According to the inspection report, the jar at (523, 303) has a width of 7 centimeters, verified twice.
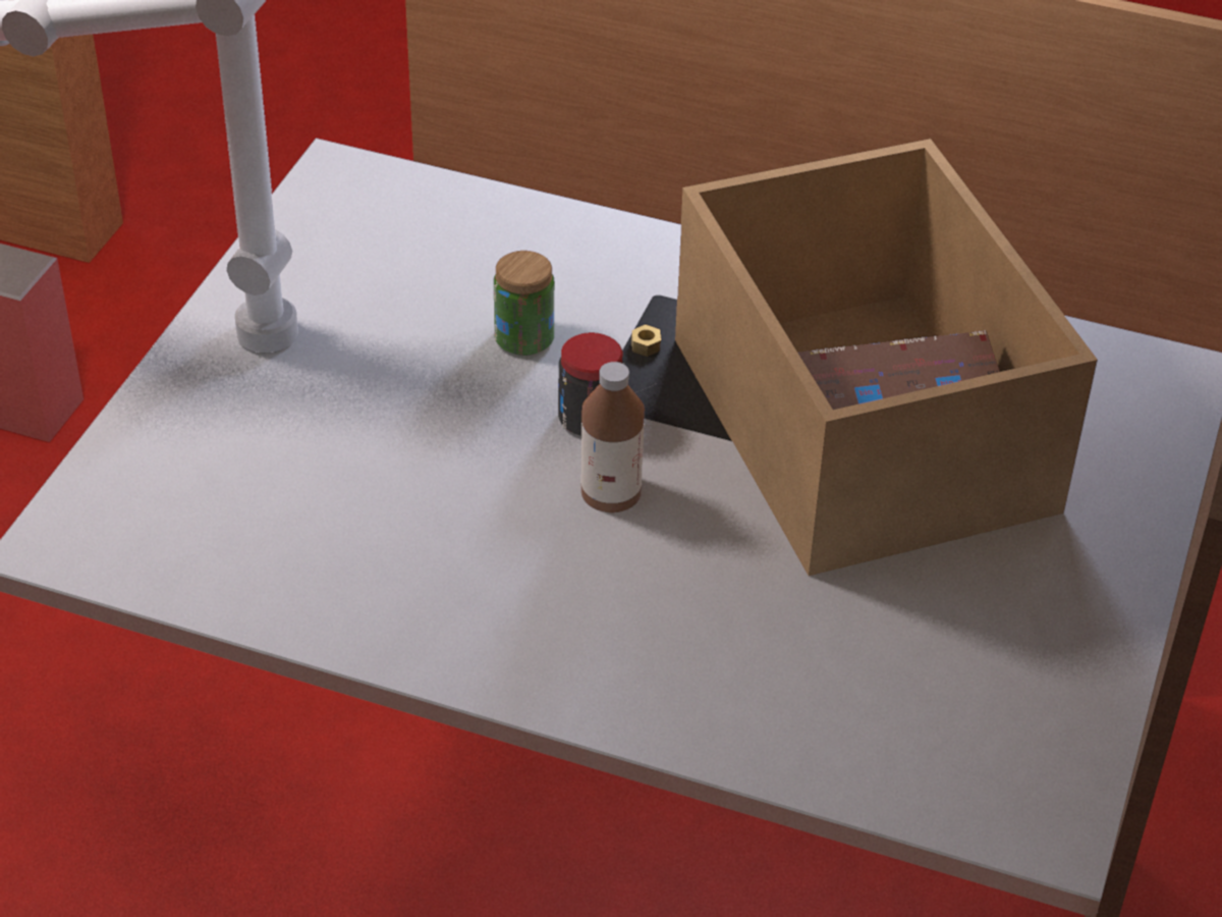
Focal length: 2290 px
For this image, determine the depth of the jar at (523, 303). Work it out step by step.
Real size = 7.0 cm (your figure)
Endpoints: (494, 303), (554, 303)
Size in pixels = 554 - 494 = 60 px
Depth = focal length * real size / size in pixels = 2290 * 7.0 / 60 = 267.2 cm
